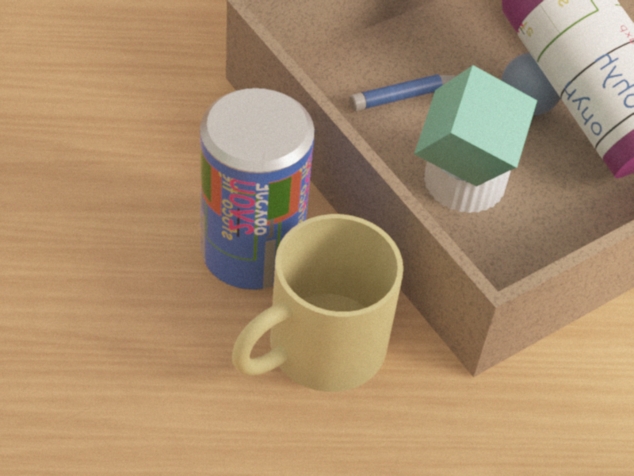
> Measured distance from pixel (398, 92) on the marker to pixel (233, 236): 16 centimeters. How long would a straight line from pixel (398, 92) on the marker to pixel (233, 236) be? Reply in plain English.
A straight line from pixel (398, 92) on the marker to pixel (233, 236) would be 16 centimeters long.
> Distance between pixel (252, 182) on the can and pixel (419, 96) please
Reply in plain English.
The 3D distance between pixel (252, 182) on the can and pixel (419, 96) comes to 18.4 centimeters.
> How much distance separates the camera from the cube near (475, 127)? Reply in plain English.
The depth of the cube near (475, 127) is 56.3 centimeters.
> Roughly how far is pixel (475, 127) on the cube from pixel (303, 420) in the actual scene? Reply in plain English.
In the real scene, pixel (475, 127) on the cube and pixel (303, 420) are separated by 15.8 centimeters, point to point.
